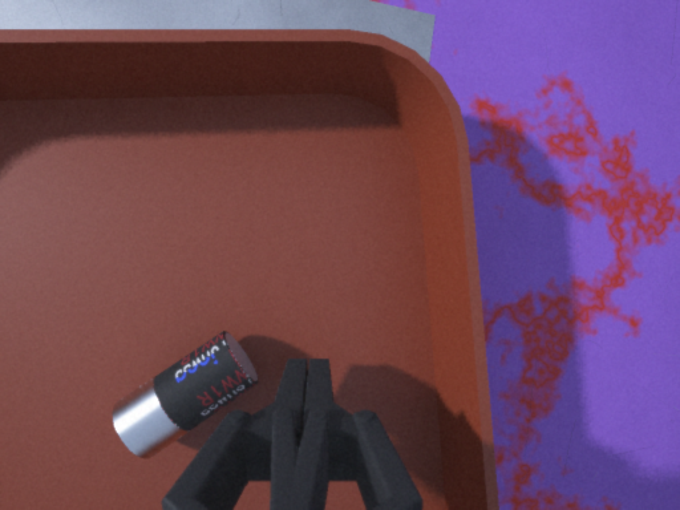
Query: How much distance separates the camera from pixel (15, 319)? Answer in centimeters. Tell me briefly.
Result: Approximately 17.7 centimeters.
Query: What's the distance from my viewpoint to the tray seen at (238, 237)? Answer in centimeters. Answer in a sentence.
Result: It's 19 centimeters away.
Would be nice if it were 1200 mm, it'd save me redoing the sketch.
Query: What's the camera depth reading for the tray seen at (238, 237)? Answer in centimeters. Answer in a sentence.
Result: I'd estimate 19 centimeters.
